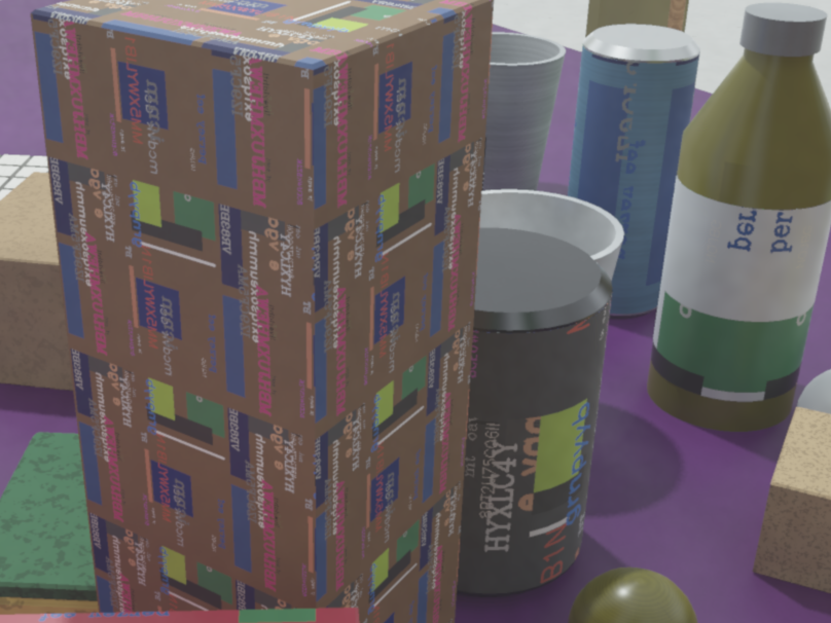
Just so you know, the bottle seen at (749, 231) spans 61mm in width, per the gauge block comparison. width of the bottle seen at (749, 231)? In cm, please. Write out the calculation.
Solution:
Physical span ~ 6.1 cm, as given
No estimate is needed, so the answer is 6.1 cm.
